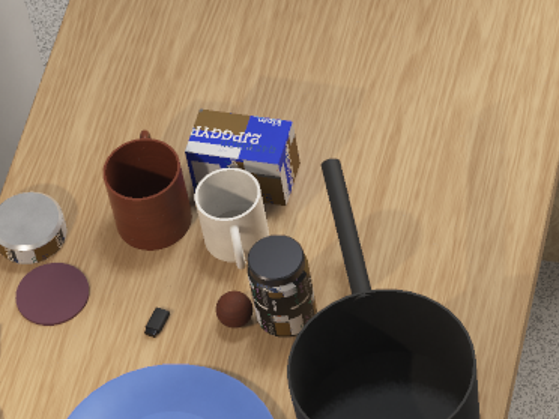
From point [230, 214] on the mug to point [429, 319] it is 0.32 m.
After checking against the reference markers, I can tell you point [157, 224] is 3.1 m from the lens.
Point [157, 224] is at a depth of 3.1 m.
